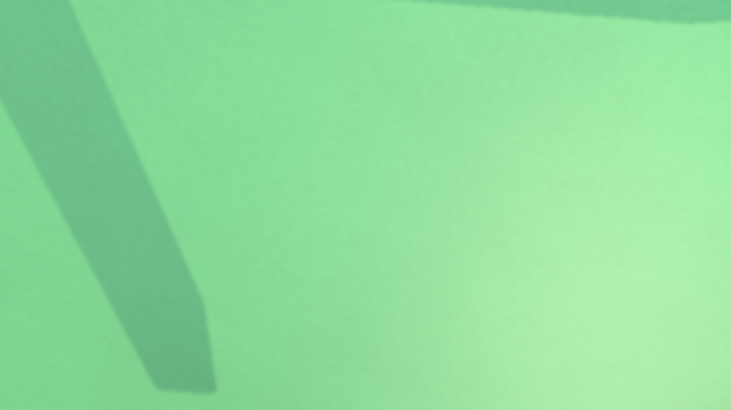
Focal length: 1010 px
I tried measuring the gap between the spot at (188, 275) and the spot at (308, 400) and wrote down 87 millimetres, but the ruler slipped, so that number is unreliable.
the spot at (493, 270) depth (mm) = 118
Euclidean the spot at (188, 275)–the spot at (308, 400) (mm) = 23
